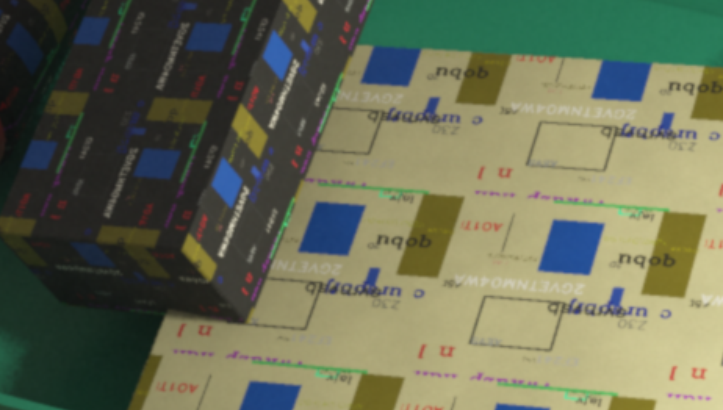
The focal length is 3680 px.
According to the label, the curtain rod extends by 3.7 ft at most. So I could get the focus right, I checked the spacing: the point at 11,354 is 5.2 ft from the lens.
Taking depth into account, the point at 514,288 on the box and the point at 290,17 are 0.5 ft apart.
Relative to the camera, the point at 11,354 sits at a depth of 5.2 ft.
